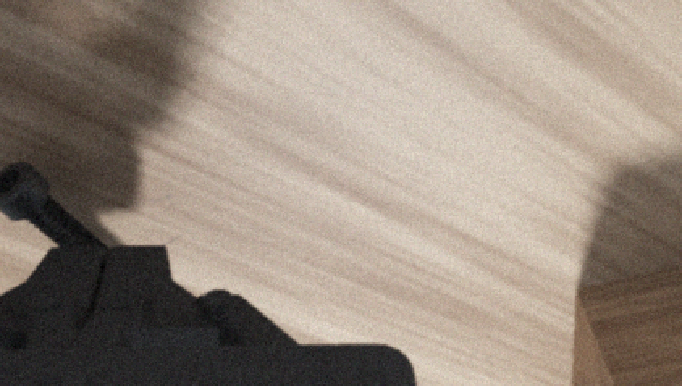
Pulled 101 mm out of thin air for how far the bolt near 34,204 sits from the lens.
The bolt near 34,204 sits 160 mm from the camera.
